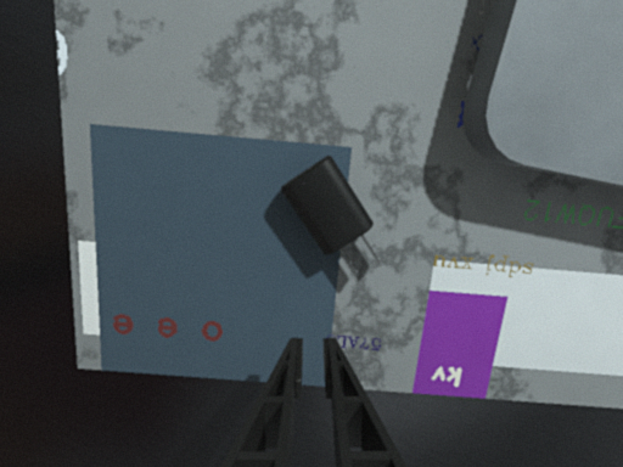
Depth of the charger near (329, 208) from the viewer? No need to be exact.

about 18 cm

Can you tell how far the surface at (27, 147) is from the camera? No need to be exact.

about 19 cm

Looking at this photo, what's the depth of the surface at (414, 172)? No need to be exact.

about 19 cm

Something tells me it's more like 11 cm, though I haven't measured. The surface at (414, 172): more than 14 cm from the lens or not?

yes

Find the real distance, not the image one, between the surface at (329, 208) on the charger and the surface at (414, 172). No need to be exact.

about 5 cm

